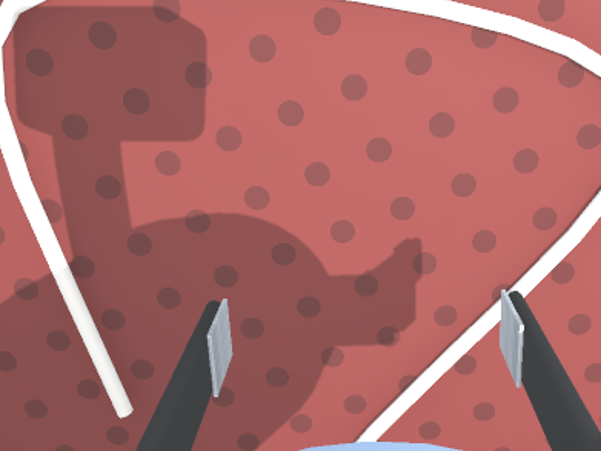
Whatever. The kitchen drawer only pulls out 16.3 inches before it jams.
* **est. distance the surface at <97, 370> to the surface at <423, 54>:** 6 inches
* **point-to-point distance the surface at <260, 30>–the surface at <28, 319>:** 5 inches
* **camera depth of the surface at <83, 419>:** 9.6 inches
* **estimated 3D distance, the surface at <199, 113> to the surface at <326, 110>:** 1.6 inches
